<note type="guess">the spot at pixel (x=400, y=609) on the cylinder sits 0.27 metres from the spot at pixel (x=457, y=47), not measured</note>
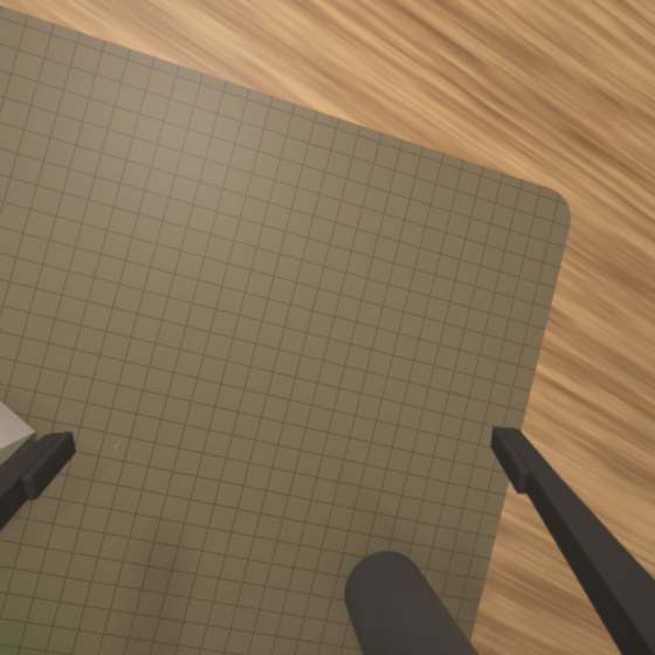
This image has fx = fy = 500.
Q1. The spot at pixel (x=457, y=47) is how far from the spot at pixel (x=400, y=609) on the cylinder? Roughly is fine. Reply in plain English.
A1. Roughly 0.23 metres in a straight line.

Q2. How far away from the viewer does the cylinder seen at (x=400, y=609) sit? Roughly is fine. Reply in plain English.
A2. It's 0.17 metres away.

